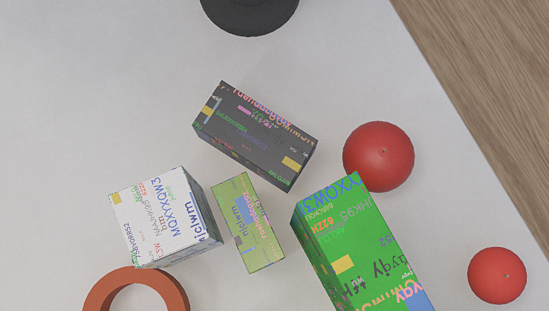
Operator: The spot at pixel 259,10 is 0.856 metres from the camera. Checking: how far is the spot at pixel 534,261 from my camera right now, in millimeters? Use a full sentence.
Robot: Relative to the camera, the spot at pixel 534,261 sits at a depth of 846 millimetres.
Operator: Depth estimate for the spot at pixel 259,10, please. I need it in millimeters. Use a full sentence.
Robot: The depth of the spot at pixel 259,10 is 856 millimetres.
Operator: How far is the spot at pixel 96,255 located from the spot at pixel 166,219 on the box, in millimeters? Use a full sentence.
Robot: Between the spot at pixel 166,219 on the box and the spot at pixel 96,255, the distance is 225 millimetres.
